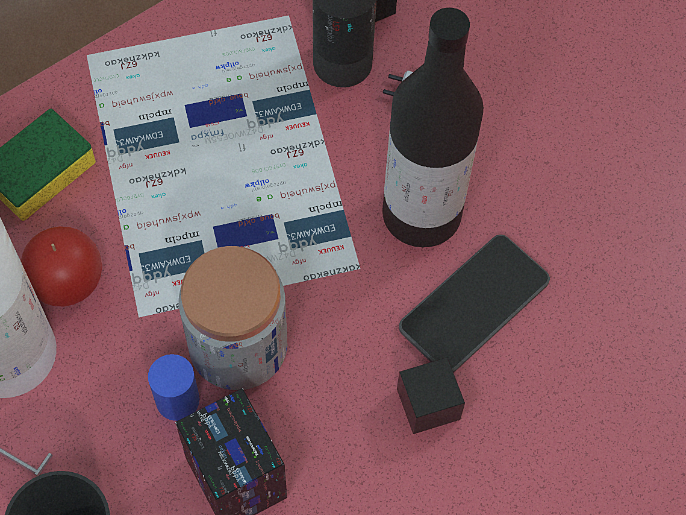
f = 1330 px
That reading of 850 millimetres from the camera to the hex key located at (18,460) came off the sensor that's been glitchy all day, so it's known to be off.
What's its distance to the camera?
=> 1156 millimetres
